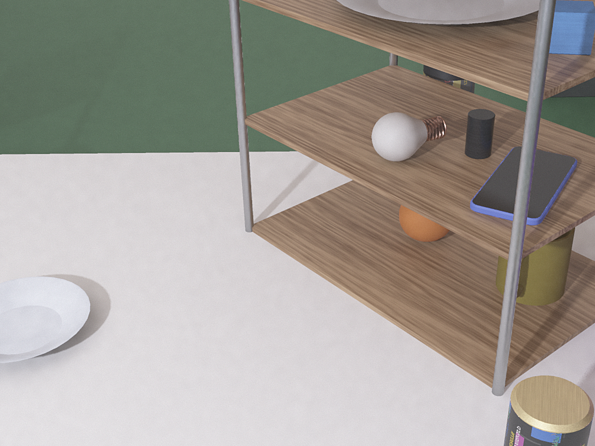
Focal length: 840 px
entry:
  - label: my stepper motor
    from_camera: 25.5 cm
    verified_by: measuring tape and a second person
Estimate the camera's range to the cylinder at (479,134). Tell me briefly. About 93.4 cm from the camera.
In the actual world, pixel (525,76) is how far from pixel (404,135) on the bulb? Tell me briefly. I'd say 20.2 cm.
